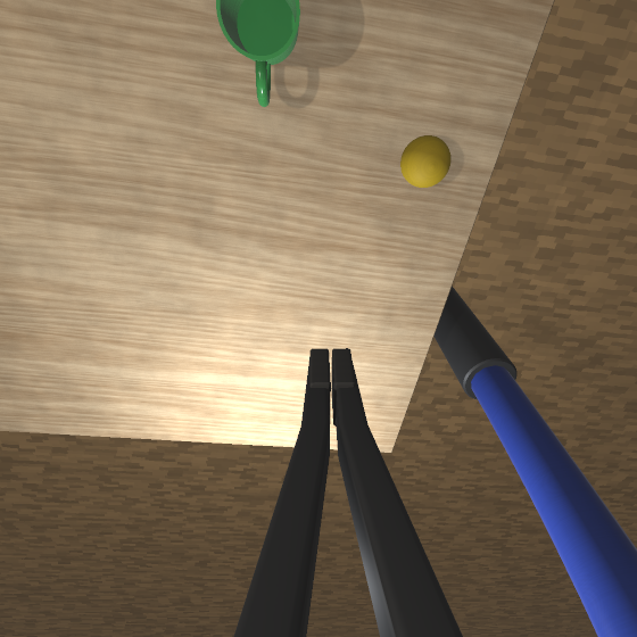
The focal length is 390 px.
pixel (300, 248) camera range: 53 cm
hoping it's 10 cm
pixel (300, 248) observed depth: 53 cm
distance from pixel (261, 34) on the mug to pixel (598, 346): 182 cm
